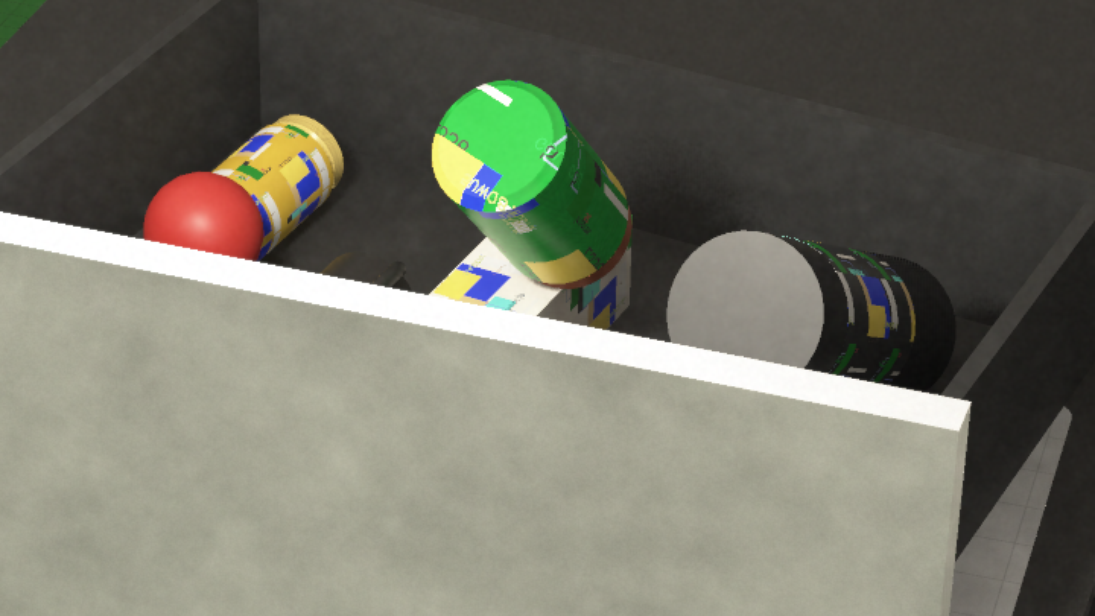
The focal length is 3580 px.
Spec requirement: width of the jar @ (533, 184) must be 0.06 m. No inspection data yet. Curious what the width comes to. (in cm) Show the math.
Depth: about 201.8 cm
Edges: (480, 230), (587, 141)
Apparent size = sqrt((587 - 480)^2 + (230 - 141)^2) = 139 px
Physical size = depth * apparent size / focal length = 201.8 * 139 / 3580 = 7.8 cm
